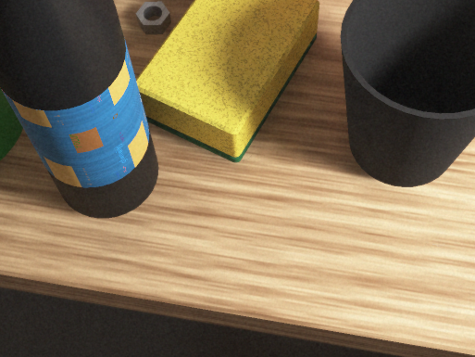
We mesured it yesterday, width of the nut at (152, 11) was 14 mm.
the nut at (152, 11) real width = 14 mm.
